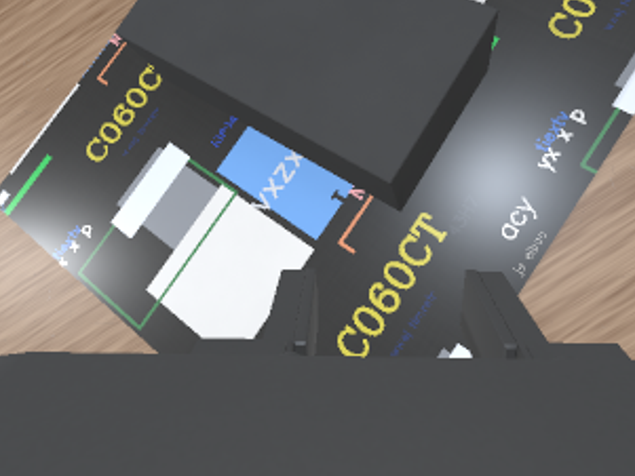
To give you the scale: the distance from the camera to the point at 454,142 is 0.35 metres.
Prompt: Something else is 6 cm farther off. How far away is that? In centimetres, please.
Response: 41 cm.

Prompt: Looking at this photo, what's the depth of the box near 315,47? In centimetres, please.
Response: 30.6 cm.

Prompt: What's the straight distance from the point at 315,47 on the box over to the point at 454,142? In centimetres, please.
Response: 12.6 cm.

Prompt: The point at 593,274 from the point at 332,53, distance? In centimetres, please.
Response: 22.6 cm.

